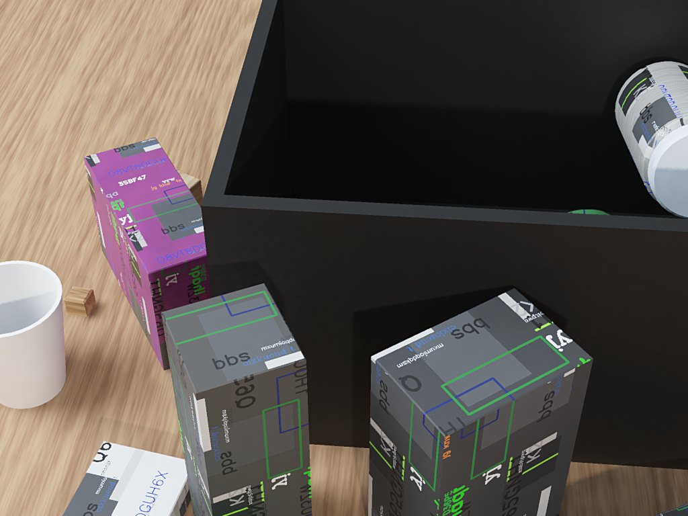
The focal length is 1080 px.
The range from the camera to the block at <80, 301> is 88.4 centimeters.
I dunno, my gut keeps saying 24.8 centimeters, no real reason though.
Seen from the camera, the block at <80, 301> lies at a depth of 88.4 centimeters.
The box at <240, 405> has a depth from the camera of 59.5 centimeters.
